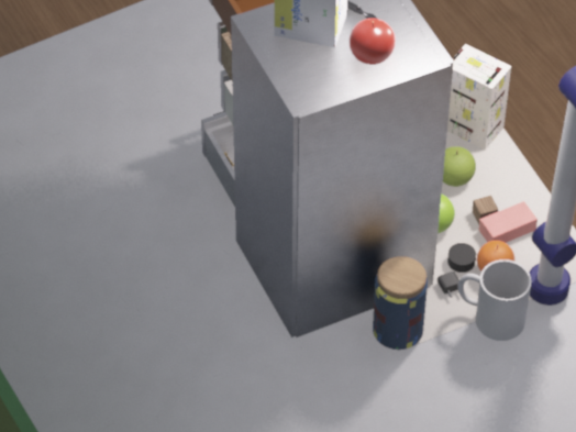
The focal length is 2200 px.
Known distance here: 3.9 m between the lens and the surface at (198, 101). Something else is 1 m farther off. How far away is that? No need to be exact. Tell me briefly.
That would be 4.9 m.
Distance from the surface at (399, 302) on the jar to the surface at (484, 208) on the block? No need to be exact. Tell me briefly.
Straight line: 0.3 m.
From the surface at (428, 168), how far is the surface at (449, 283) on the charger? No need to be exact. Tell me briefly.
Straight line: 0.3 m.
